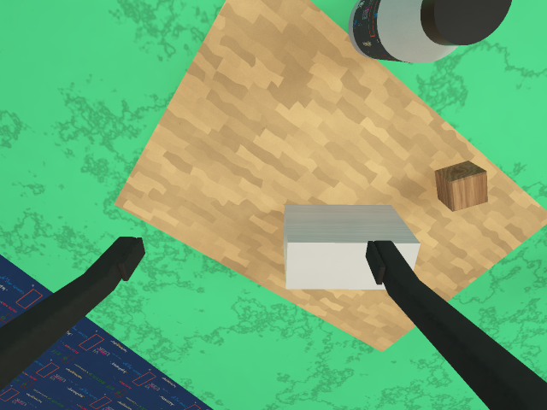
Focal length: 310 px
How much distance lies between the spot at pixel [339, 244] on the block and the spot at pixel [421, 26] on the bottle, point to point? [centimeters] 14.8
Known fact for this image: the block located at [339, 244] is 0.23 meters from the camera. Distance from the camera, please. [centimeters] 23
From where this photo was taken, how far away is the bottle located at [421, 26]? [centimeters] 13.5
